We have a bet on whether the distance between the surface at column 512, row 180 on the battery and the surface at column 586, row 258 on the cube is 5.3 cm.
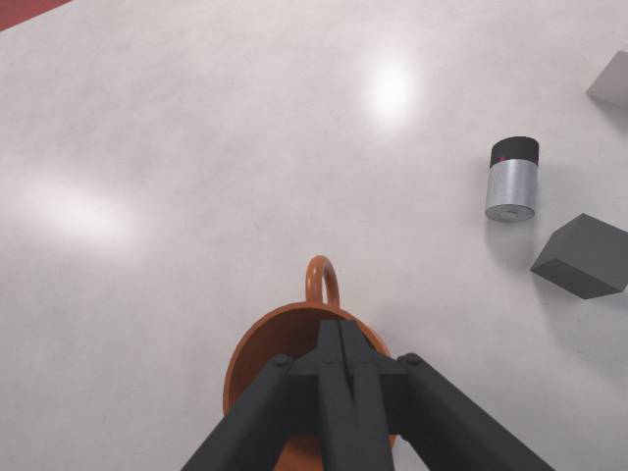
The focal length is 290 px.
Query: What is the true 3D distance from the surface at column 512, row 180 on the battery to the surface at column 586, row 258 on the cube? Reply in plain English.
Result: The vector from the surface at column 512, row 180 on the battery to the surface at column 586, row 258 on the cube has a length of 7 cm.
